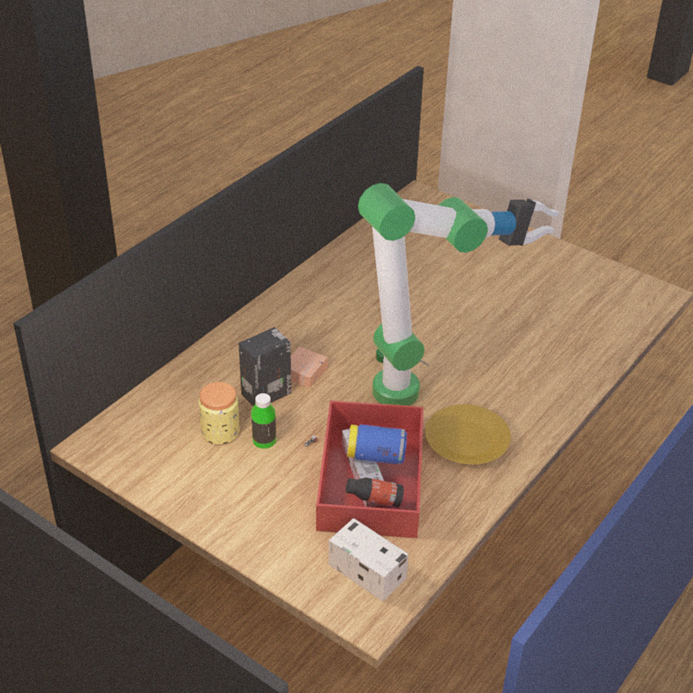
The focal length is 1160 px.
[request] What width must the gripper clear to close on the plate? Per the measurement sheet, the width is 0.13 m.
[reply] 0.13 m
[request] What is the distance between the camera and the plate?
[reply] 1.79 m
